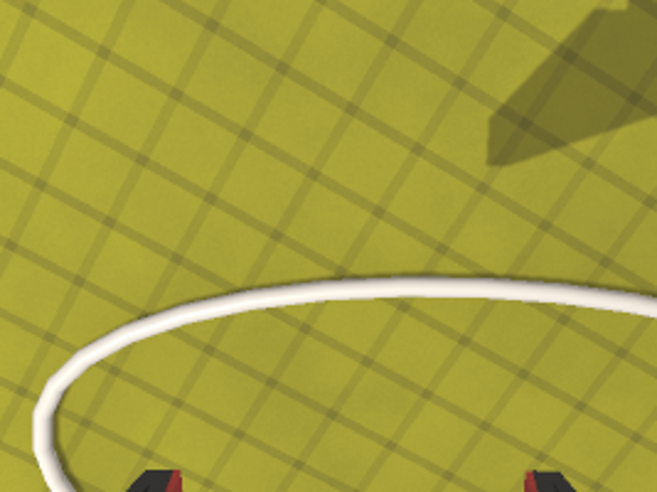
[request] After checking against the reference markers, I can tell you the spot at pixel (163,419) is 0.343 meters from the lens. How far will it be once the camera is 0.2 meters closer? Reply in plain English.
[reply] It works out to 0.143 meters.
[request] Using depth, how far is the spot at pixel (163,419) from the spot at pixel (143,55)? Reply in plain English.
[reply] Straight line: 0.133 meters.
